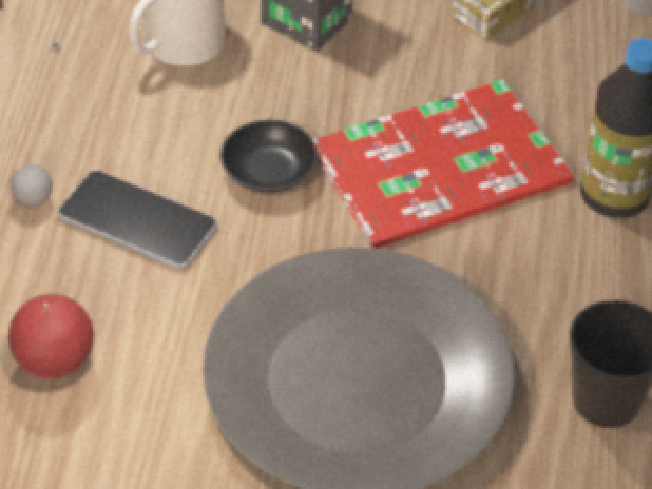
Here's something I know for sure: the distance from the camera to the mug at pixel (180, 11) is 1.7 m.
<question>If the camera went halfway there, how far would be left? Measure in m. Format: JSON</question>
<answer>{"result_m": 0.85}</answer>
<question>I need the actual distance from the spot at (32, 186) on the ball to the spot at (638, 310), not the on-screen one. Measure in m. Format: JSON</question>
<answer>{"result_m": 0.56}</answer>
